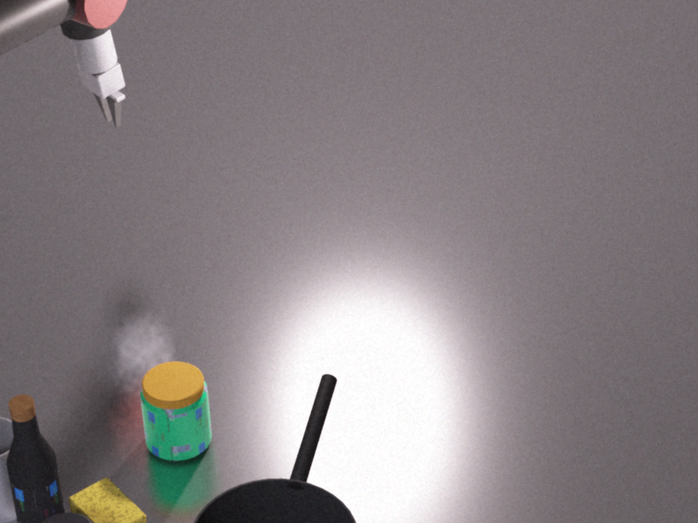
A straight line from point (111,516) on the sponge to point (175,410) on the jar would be 0.16m long.
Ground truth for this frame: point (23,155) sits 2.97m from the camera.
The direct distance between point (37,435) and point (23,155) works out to 0.9m.
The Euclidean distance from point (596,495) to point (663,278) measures 0.47m.
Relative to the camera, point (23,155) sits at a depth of 2.97m.
